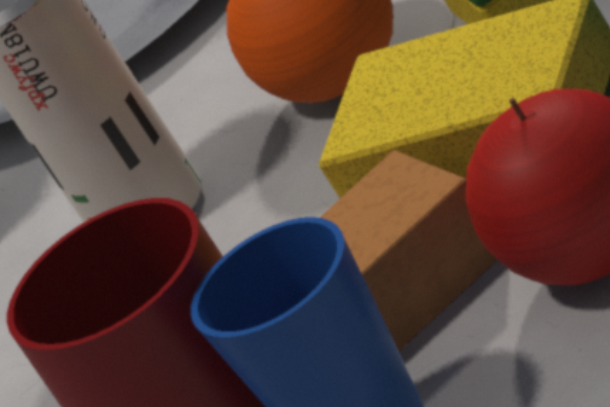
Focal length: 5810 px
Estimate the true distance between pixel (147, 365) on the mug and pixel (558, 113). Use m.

0.19

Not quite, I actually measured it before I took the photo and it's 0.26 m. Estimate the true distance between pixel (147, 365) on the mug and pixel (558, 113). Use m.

0.26

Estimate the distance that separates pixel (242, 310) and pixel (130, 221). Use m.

0.1

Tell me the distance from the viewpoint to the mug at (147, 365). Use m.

3.13

